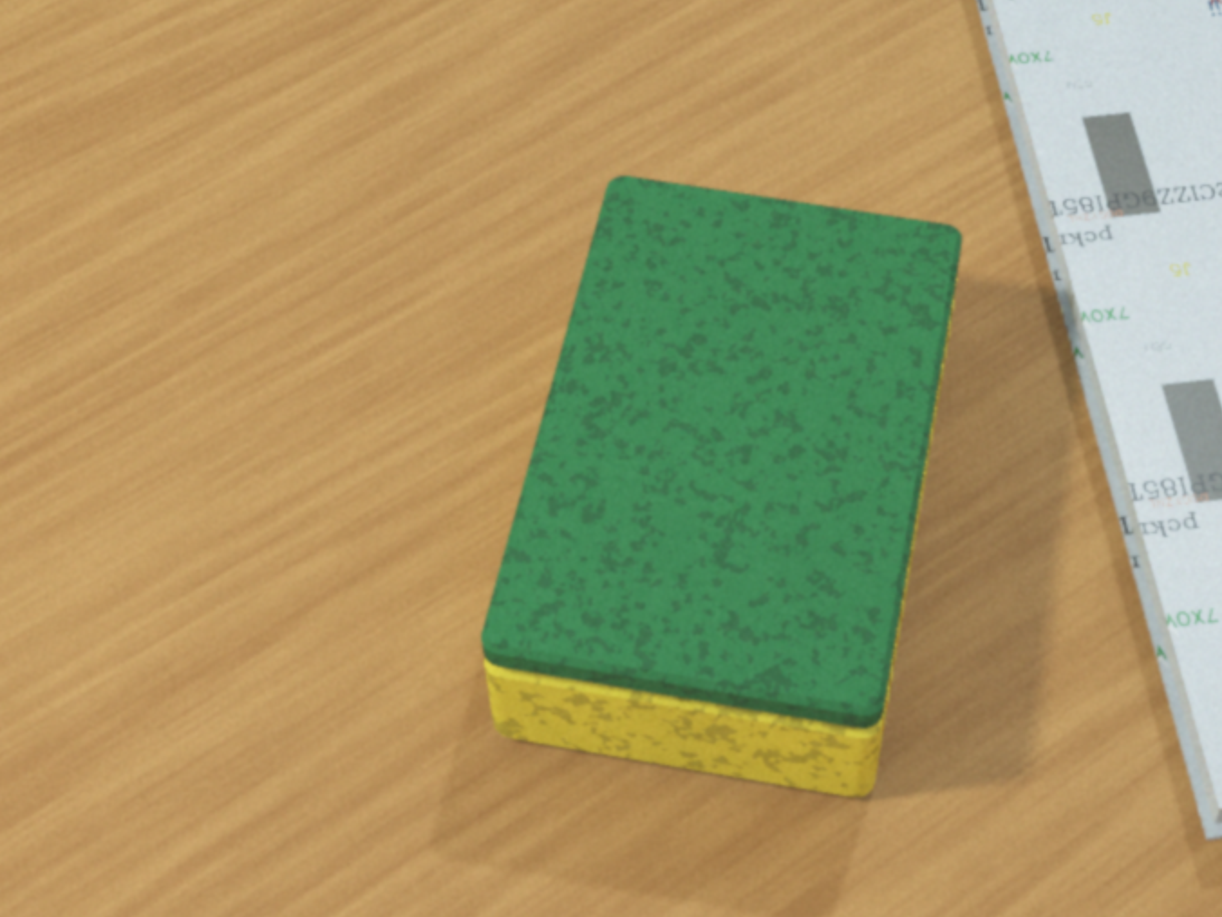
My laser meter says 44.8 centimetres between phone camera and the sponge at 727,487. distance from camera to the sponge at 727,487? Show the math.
Depth = 44.8 cm (as stated)
So the depth is 44.8 cm.
